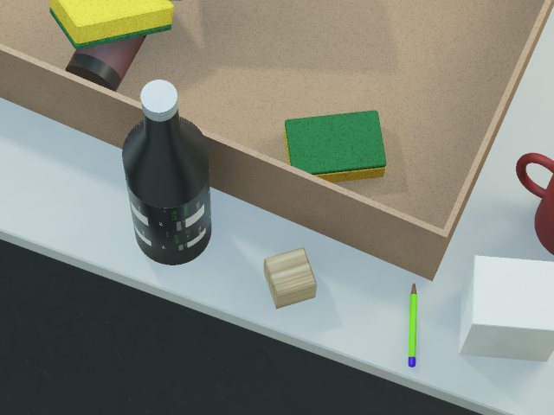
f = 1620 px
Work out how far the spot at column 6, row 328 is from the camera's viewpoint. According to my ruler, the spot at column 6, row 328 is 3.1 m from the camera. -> 3.1 m
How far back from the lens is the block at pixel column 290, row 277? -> 2.06 m
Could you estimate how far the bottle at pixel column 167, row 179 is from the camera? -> 1.88 m
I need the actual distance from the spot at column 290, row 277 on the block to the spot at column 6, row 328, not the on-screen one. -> 1.18 m
